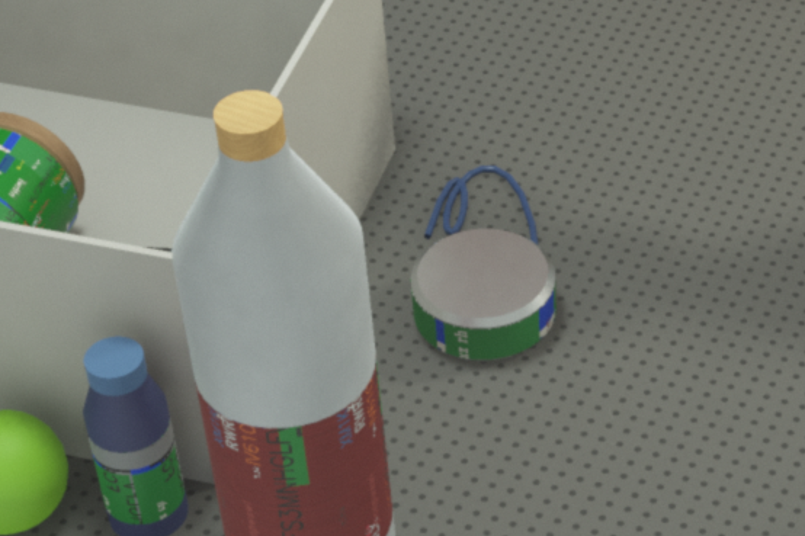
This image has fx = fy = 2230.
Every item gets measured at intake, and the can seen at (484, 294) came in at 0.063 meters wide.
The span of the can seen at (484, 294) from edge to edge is 0.063 meters.
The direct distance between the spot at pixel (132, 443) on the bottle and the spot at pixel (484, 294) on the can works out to 0.179 meters.
